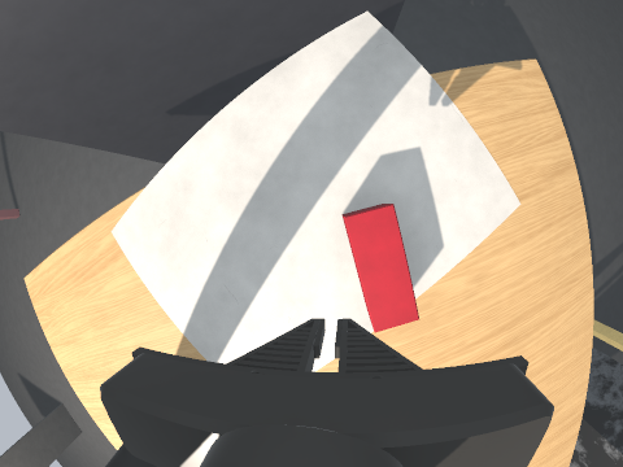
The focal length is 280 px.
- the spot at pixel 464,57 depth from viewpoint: 0.971 metres
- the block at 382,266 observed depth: 0.229 metres
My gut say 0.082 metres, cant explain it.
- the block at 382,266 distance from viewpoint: 0.229 metres
